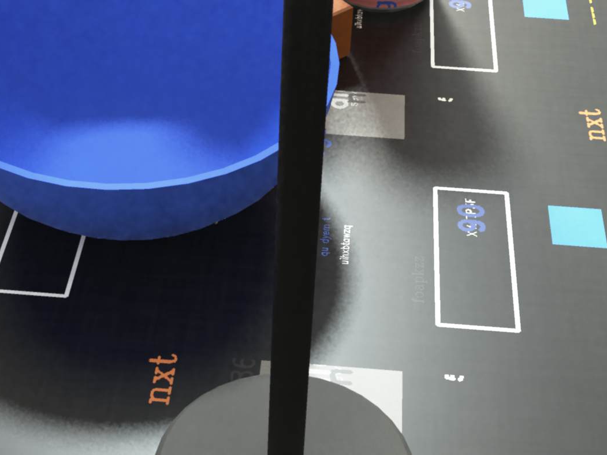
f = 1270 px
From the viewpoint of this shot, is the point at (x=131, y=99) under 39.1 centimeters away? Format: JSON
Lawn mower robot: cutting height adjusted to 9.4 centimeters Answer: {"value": false}
